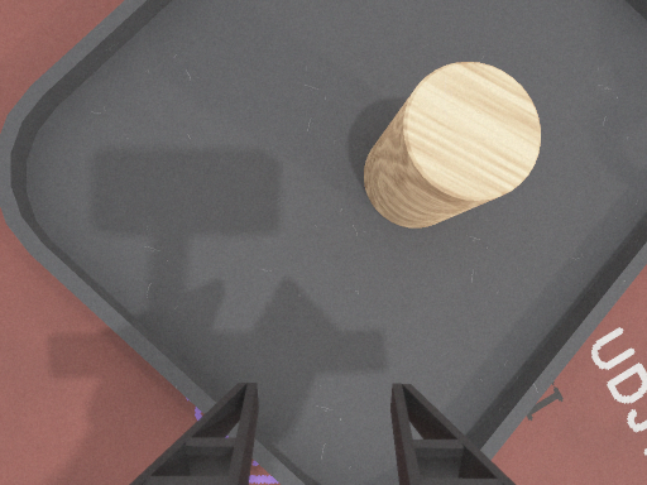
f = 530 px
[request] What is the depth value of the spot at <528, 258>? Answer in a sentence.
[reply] In camera coordinates, the spot at <528, 258> has a depth of 241 mm.
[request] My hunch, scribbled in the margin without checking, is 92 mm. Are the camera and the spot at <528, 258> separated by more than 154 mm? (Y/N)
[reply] Y
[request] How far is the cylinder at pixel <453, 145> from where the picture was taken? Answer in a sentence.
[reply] The cylinder at pixel <453, 145> is at a depth of 168 mm.
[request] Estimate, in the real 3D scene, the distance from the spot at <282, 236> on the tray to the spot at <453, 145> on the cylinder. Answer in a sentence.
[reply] The Euclidean distance from the spot at <282, 236> on the tray to the spot at <453, 145> on the cylinder measures 90 mm.
